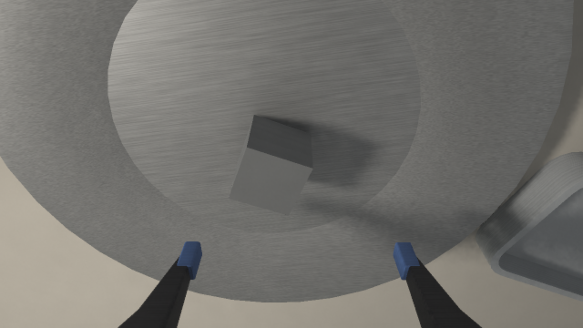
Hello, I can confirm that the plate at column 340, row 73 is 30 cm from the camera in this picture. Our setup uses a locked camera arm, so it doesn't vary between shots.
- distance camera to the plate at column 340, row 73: 30 cm
